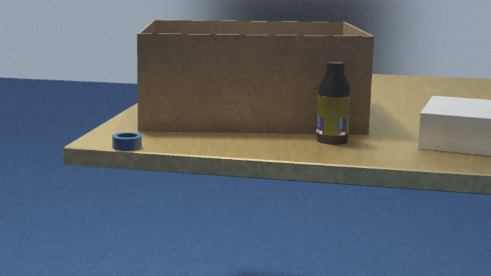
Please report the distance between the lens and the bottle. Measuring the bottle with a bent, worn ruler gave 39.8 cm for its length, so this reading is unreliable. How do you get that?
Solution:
Actual size ≈ 13.5 cm
Edge pixels: (331, 144), (335, 61)
Apparent size = √((335 − 331)² + (144 − 61)²) = 83 px
Focal length ≈ 750 px
Depth = focal length × actual size ÷ apparent size = 750 × 13.5 ÷ 83 = 122.0 cm
